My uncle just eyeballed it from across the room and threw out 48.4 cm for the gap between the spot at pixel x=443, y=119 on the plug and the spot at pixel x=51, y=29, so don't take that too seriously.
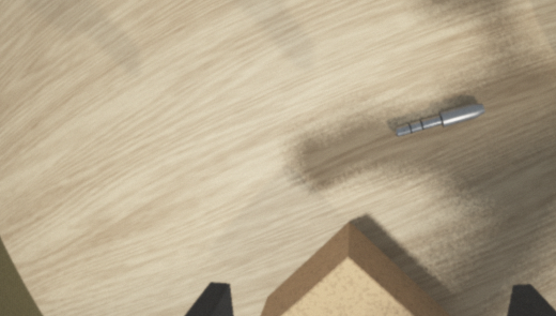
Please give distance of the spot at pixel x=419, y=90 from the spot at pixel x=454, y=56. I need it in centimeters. Approx. 3.2 centimeters
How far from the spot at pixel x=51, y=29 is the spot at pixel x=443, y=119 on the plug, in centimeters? Approx. 29.5 centimeters
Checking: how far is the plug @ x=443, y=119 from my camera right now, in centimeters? Approx. 22.4 centimeters
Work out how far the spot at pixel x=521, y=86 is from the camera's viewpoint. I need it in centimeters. Approx. 21.9 centimeters
